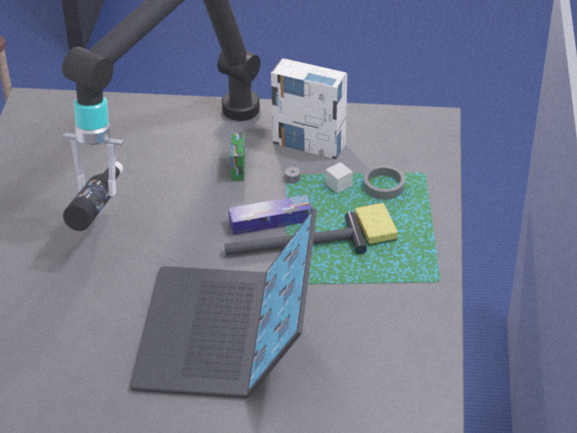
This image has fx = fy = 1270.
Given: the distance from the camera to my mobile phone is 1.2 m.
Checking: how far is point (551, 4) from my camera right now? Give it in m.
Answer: 4.82 m.
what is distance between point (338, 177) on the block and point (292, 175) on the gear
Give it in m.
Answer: approx 0.11 m
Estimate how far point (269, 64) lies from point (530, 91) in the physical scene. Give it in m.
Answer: Close to 0.93 m.
